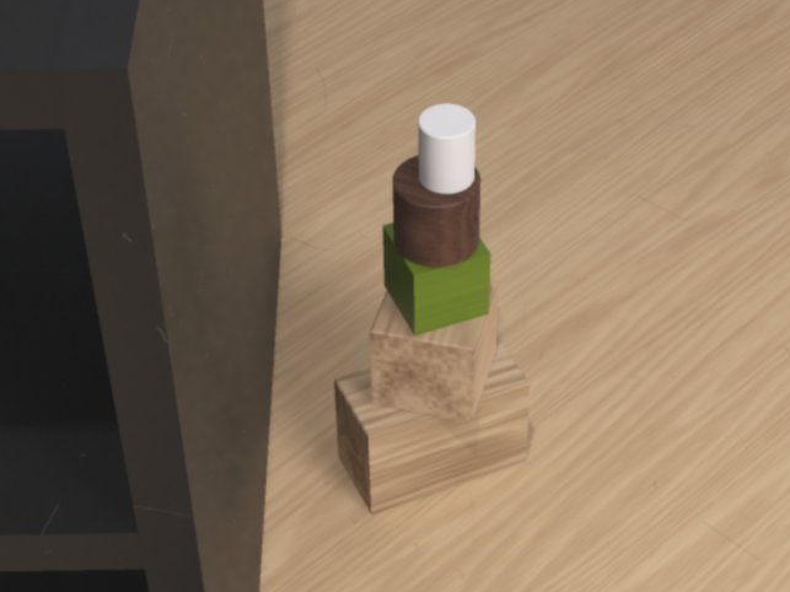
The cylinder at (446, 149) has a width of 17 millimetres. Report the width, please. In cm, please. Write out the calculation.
Actual span = 1.7 cm (as stated)
No estimate is needed, so the answer is 1.7 cm.
